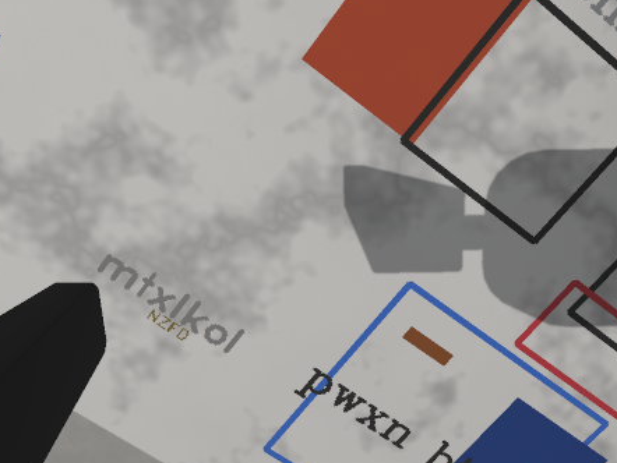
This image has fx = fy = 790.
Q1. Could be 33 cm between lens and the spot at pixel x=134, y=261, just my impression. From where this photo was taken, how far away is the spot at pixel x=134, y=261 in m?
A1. Somewhere near 0.256 m.

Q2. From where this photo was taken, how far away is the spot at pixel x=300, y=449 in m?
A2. 0.28 m from the camera.

